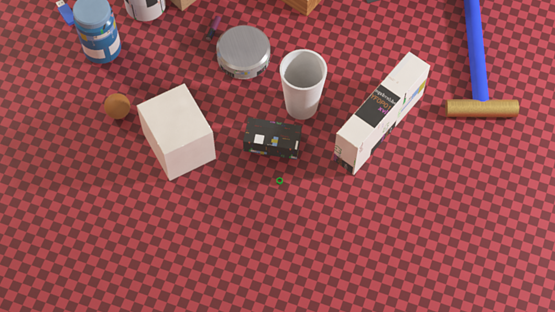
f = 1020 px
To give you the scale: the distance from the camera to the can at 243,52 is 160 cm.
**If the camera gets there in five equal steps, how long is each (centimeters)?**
32 cm

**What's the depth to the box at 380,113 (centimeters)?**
149 cm

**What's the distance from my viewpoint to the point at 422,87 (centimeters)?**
157 cm

